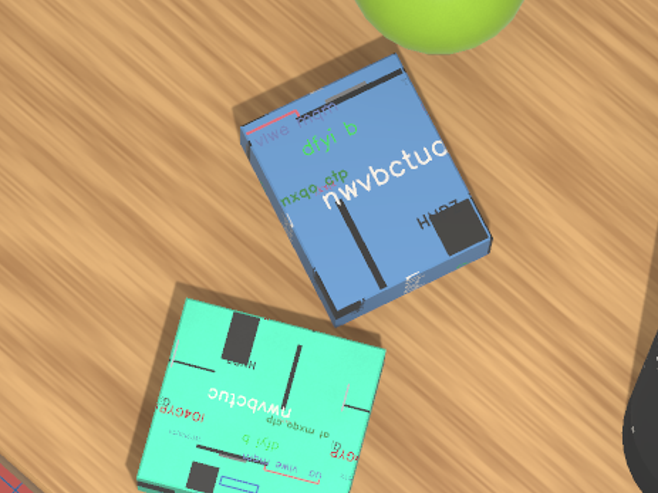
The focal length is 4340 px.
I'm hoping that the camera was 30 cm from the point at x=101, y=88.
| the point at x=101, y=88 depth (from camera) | 176 cm |
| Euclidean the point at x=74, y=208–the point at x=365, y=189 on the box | 12 cm |
